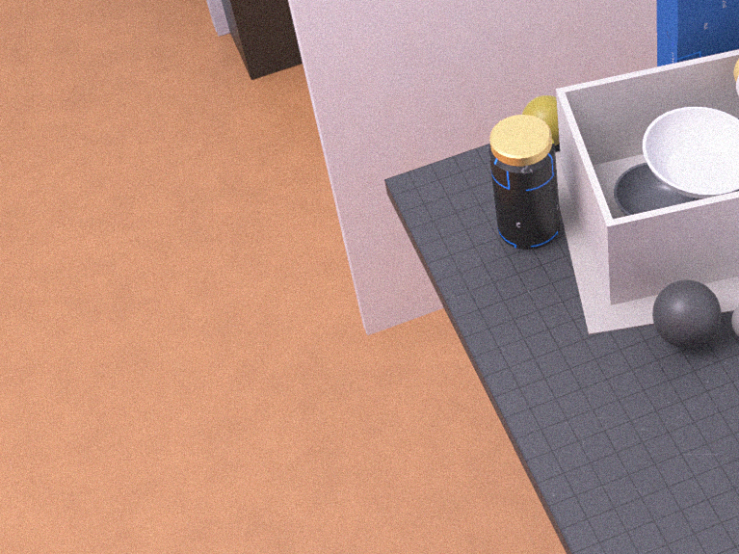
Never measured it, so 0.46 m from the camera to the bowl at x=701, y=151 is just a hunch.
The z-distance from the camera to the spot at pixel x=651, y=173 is 1.66 m.
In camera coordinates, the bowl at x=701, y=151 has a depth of 1.61 m.
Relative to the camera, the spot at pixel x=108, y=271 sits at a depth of 2.58 m.
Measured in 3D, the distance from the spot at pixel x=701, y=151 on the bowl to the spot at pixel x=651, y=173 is 0.07 m.
